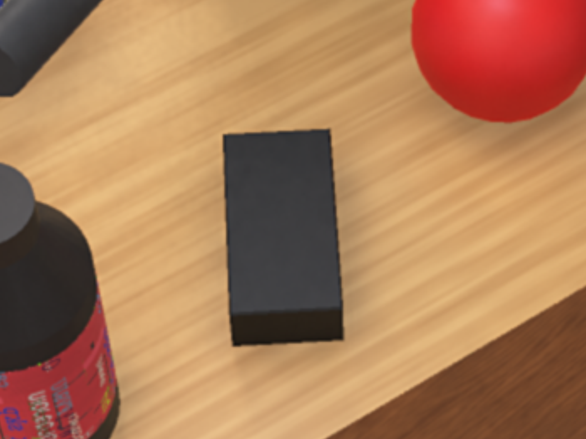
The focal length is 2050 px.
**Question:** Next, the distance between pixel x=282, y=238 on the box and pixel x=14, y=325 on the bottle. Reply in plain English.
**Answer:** Approximately 12.9cm.

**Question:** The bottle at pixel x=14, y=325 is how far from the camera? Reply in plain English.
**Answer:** The bottle at pixel x=14, y=325 sits about 60.9cm away.

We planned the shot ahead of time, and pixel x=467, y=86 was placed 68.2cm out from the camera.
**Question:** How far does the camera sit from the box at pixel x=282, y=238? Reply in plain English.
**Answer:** 66.7cm.

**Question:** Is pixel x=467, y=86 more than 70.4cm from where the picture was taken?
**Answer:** No

